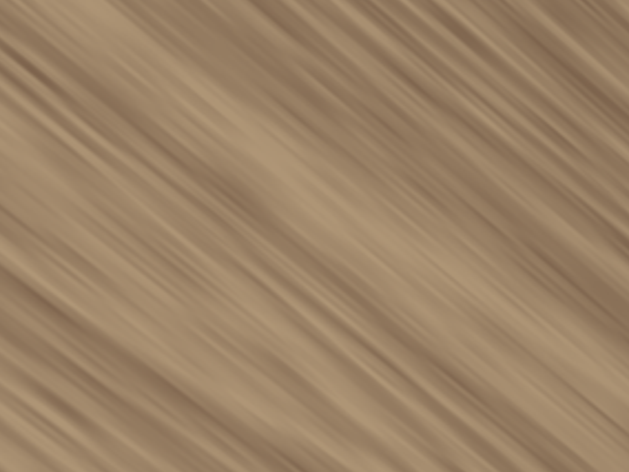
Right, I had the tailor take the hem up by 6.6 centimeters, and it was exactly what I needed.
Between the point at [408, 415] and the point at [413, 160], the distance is 4 centimeters.
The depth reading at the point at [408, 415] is 15.4 centimeters.
